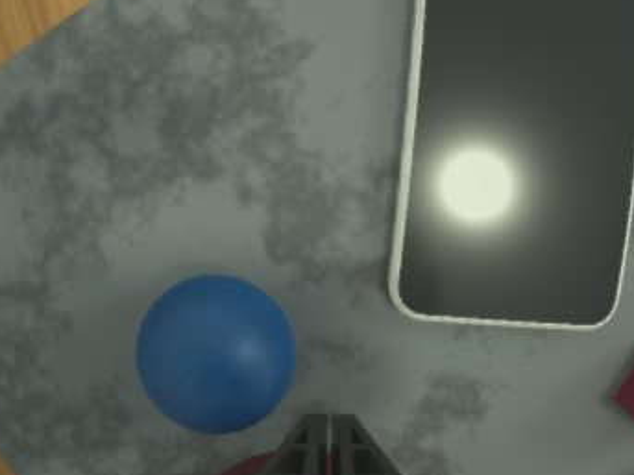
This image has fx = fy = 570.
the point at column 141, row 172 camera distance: 6.4 inches
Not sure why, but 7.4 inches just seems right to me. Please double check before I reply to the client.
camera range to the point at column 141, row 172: 6.4 inches
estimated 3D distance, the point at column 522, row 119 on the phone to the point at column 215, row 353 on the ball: 4.1 inches
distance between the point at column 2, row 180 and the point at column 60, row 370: 2.5 inches
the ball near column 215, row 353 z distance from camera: 5 inches
